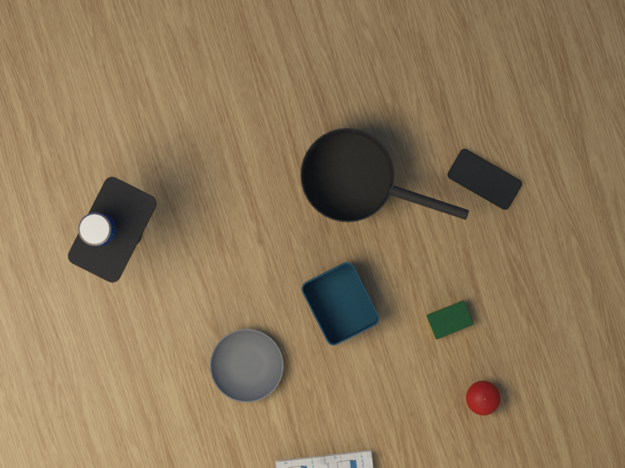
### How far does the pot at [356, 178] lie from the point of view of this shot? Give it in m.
4.83 m

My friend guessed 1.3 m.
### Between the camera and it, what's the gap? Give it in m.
4.83 m

